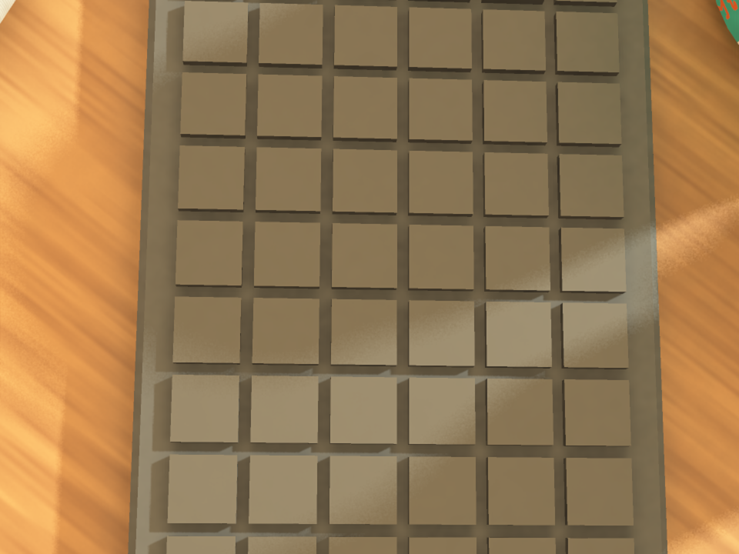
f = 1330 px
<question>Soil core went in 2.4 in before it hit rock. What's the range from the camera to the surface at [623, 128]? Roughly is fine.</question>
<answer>13 in</answer>
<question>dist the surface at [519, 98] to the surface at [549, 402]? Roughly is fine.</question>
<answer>3 in</answer>
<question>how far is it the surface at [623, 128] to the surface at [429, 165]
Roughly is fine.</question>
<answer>2 in</answer>
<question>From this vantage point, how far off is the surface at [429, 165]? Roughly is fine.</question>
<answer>13 in</answer>
